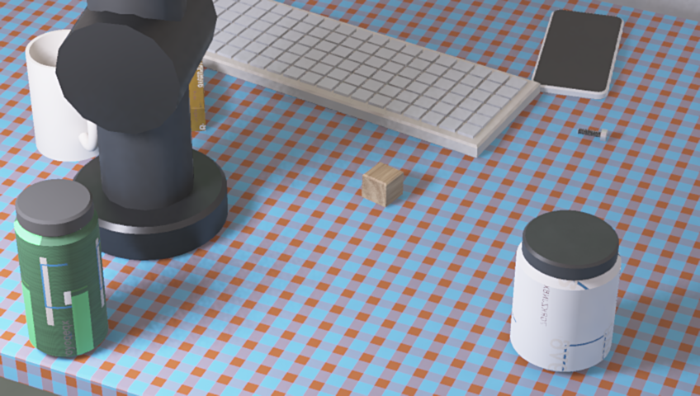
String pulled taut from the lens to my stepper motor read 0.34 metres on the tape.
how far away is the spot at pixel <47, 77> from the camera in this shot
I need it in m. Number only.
1.54
